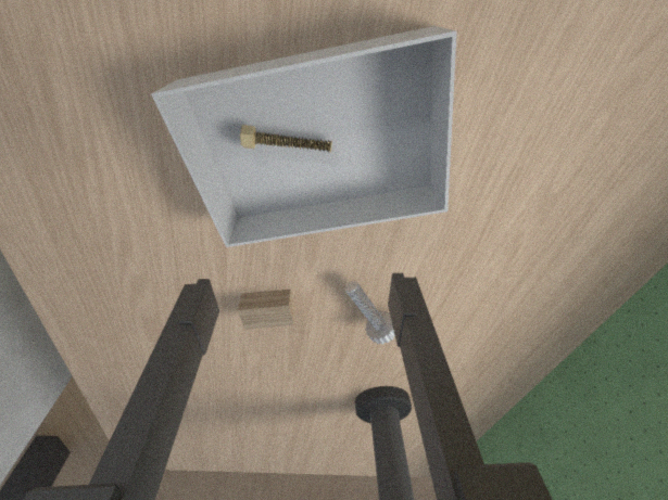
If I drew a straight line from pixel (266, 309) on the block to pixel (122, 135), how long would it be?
205 mm
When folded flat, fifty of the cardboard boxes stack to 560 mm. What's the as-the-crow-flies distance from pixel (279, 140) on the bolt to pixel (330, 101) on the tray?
48 mm
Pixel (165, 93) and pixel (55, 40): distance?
96 mm
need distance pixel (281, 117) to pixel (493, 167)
185 mm
